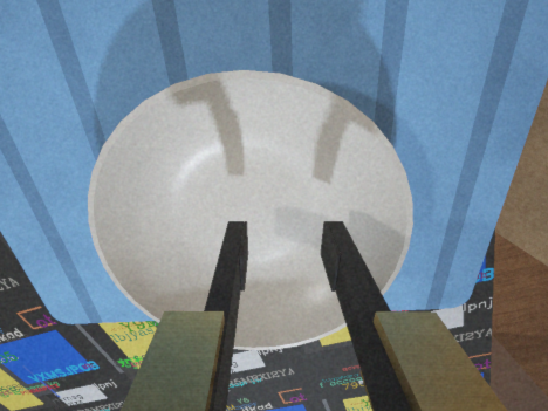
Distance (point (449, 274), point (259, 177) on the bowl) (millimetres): 167
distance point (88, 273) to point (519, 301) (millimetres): 1803
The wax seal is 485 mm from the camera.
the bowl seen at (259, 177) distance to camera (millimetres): 159
